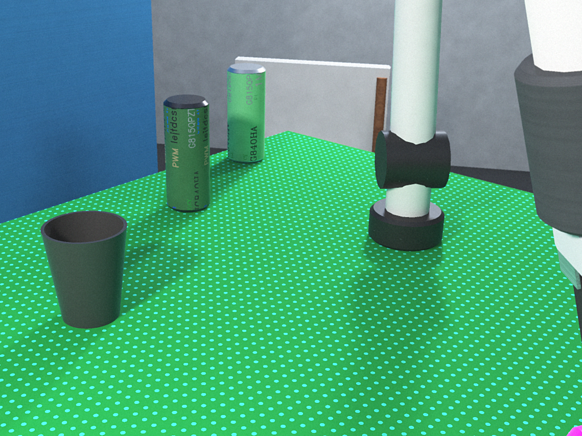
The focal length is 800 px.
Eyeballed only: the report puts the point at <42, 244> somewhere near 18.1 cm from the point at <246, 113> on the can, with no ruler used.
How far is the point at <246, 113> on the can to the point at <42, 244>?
35.9 cm
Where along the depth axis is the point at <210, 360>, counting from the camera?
67.1 cm
